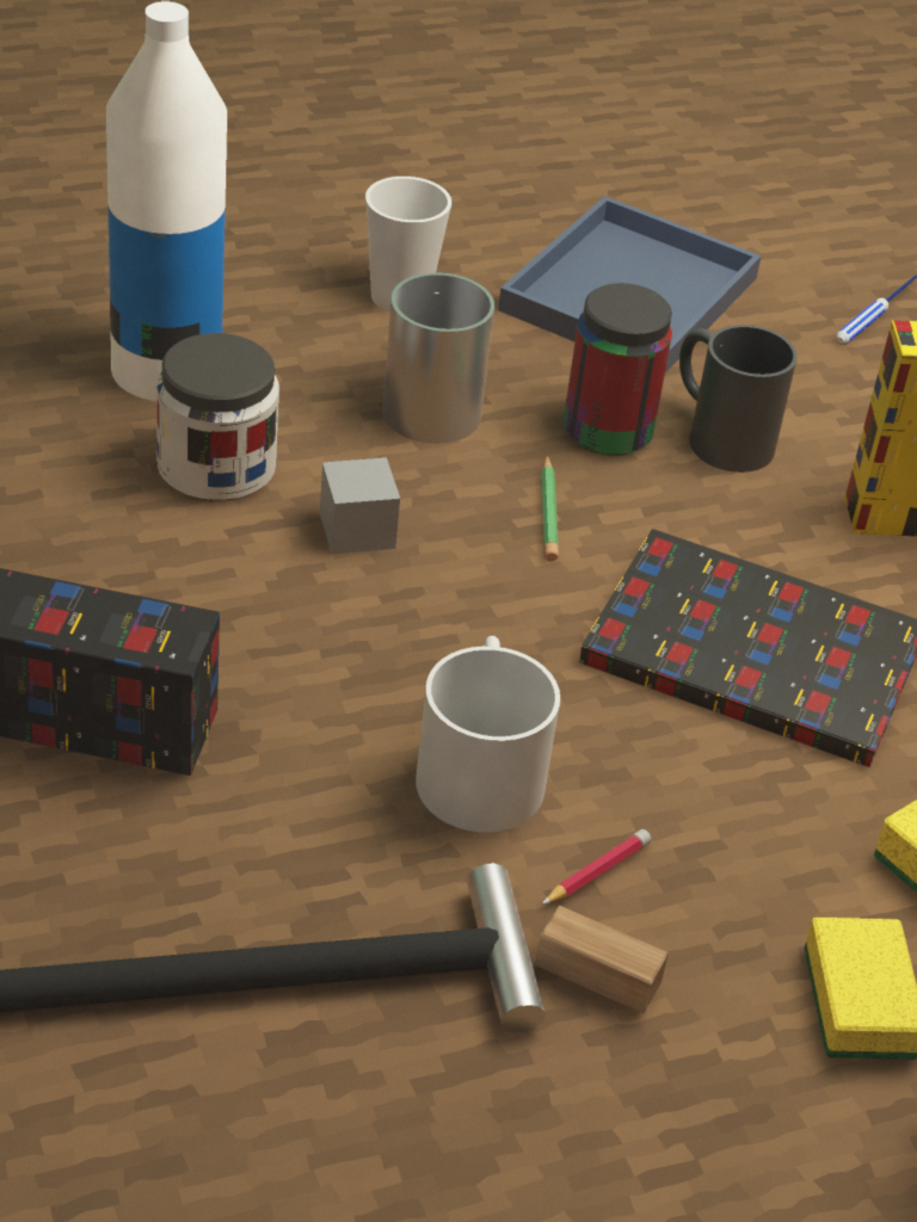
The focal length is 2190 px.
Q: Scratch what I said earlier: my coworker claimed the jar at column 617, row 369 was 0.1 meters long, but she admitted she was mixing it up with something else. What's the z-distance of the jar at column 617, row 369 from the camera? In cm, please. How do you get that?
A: True size ≈ 13.3 cm
Edges: (603, 454), (632, 285)
Apparent size = √((632 - 603)² + (454 - 285)²) = 171 px
Depth = focal length × true size / apparent size = 2190 × 13.3 / 171 = 170.3 cm
